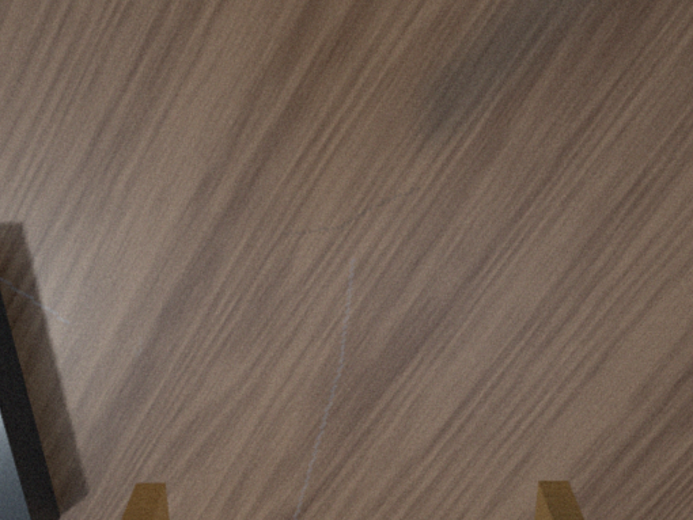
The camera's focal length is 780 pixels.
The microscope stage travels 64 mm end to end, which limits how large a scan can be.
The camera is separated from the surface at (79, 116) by 146 mm.
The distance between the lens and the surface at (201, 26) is 141 mm.
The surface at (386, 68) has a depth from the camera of 145 mm.
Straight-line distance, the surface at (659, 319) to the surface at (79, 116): 125 mm.
